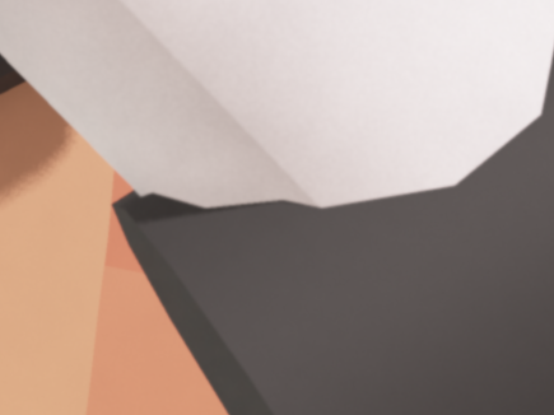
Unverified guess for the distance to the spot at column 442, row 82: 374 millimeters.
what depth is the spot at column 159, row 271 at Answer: Somewhere near 383 millimeters.
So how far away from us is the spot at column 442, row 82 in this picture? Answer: Roughly 348 millimeters from the viewpoint.
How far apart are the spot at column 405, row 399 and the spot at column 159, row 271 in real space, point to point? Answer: Looks like 62 millimeters.
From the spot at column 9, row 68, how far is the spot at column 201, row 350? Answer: Approximately 372 millimeters.
